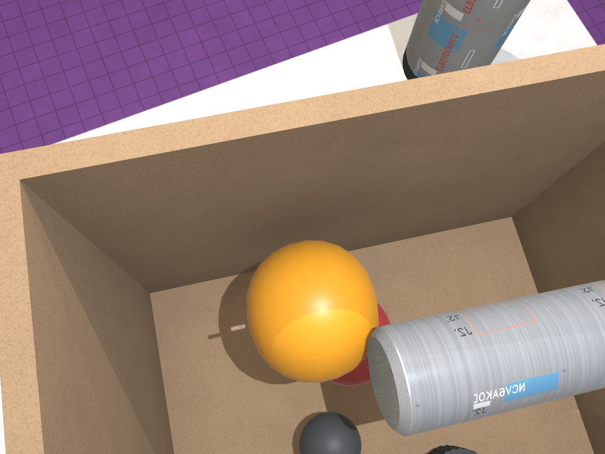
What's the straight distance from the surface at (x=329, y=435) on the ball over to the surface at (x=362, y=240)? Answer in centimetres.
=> 13.2 centimetres
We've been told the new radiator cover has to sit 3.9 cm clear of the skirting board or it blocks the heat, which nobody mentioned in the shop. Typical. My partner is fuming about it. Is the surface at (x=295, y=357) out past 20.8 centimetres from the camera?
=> yes
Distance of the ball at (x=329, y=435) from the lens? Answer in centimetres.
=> 35.2 centimetres
